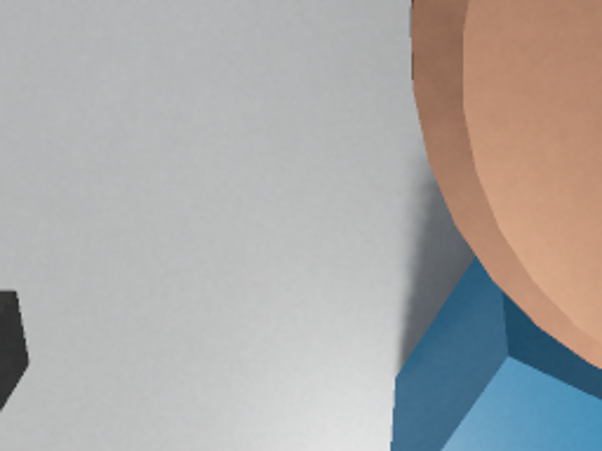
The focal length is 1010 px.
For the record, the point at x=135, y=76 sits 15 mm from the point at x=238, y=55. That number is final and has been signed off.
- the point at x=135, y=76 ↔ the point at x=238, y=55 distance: 15 mm
